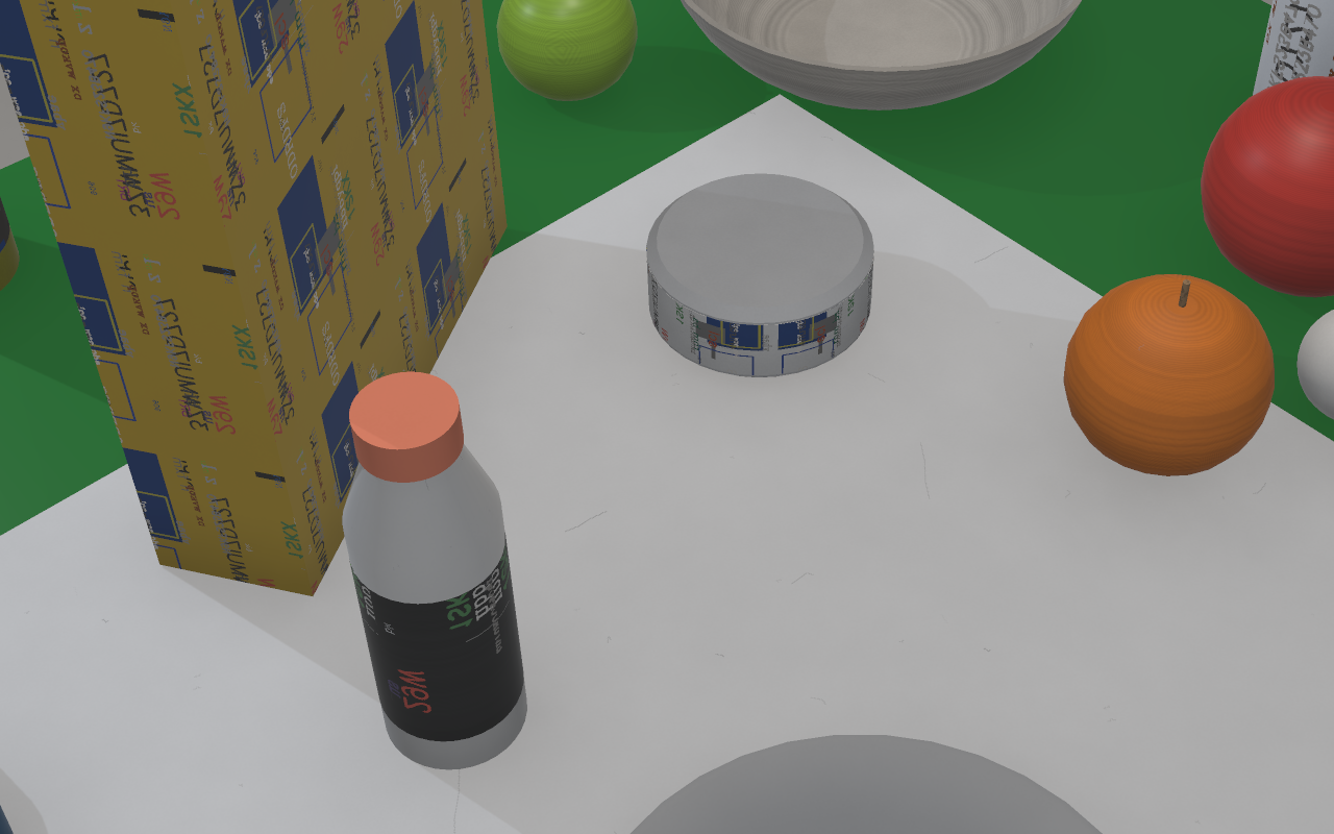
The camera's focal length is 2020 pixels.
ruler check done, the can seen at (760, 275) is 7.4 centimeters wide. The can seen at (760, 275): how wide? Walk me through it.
True size = 7.4 cm (from the question)
No estimate is needed, so the answer is 7.4 cm.
